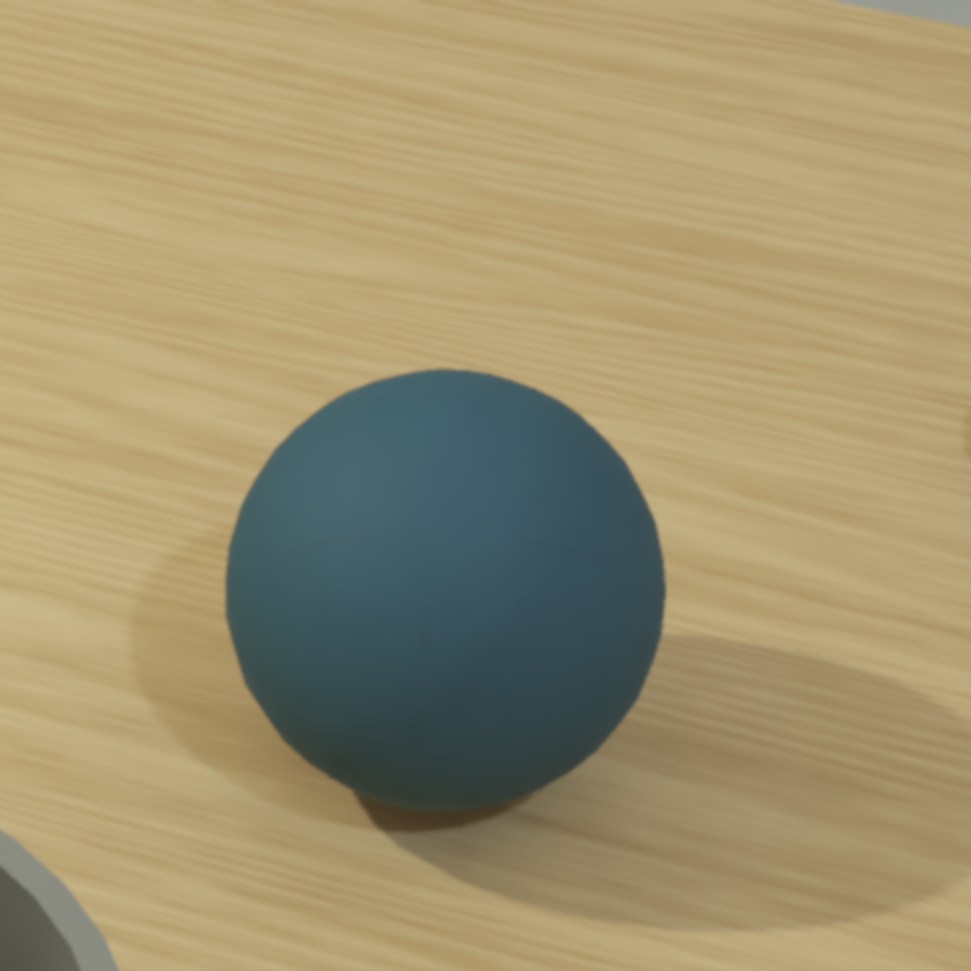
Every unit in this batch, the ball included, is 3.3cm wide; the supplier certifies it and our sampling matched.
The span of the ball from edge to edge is 3.3cm.
